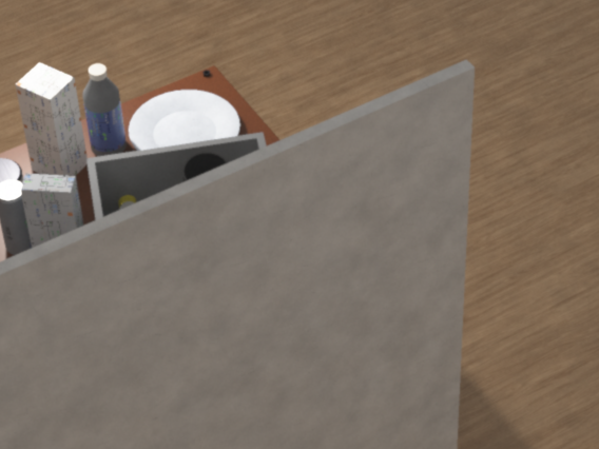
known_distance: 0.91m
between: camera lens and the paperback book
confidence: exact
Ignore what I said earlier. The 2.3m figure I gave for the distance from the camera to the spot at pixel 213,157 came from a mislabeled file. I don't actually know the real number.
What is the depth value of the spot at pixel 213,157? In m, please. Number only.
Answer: 3.04
